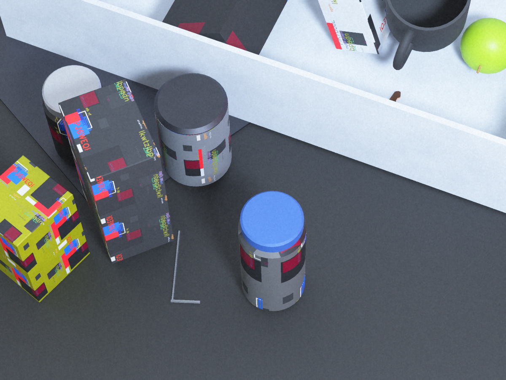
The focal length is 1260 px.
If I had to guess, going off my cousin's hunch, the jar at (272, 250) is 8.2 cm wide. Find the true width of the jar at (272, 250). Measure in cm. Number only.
6.1
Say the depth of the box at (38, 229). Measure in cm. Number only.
118
